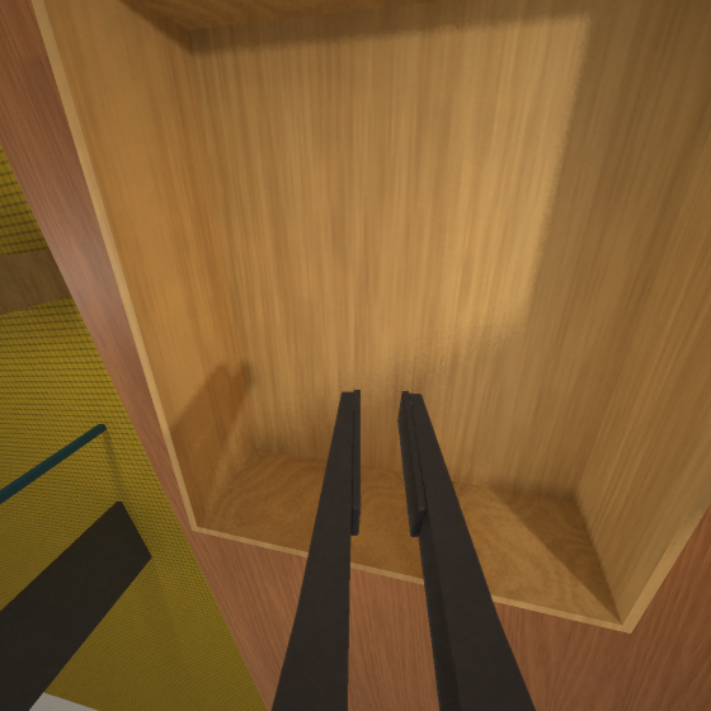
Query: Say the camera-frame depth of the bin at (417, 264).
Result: Its depth is about 0.216 m.
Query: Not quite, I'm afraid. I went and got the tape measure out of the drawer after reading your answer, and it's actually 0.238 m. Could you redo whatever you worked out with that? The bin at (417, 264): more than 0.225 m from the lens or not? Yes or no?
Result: yes
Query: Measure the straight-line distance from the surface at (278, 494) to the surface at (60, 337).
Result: It comes to 1.839 m.
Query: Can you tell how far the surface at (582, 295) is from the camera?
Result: Depth: 0.222 m.
